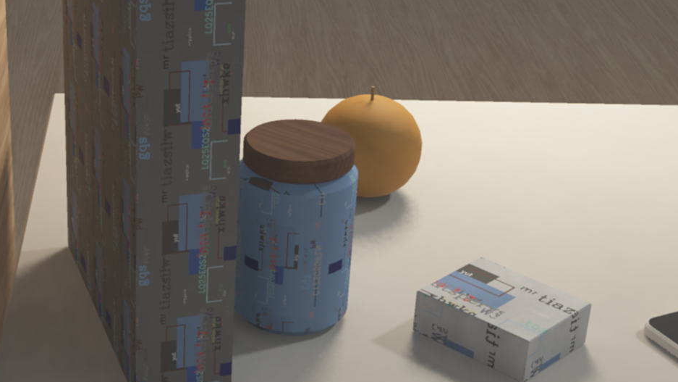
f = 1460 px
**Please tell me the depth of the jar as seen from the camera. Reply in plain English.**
I'd say 86.4 centimeters.

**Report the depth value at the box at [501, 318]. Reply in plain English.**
Its depth is about 87.5 centimeters.

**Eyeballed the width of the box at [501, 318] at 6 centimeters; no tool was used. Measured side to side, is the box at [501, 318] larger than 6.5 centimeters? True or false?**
True

